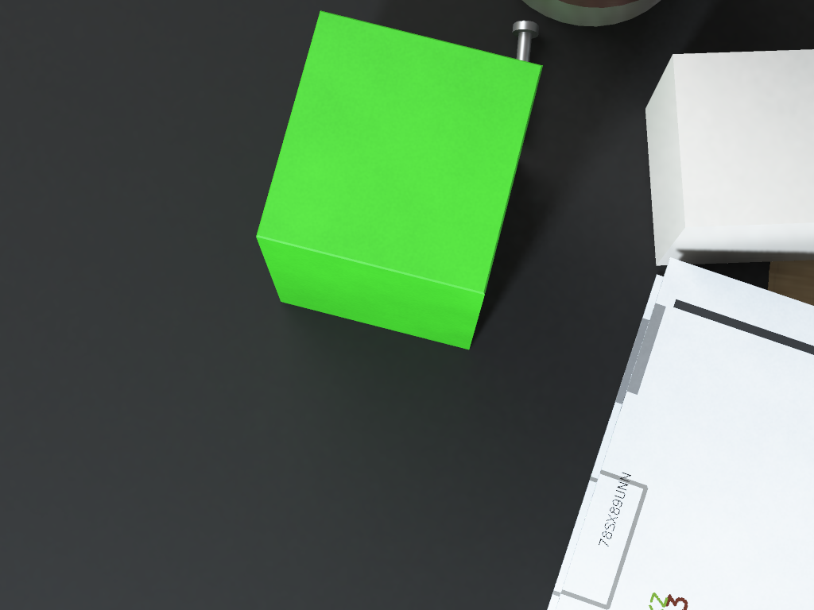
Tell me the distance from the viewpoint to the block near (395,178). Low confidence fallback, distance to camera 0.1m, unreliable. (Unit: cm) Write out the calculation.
Actual size ≈ 5.5 cm
Edges: (281, 150), (507, 207)
Size in the image = sqrt((507 - 281)^2 + (207 - 150)^2) = 233 px
Focal length ≈ 1580 px
Depth = focal length * actual size / size in the image = 1580 * 5.5 / 233 = 37.3 cm
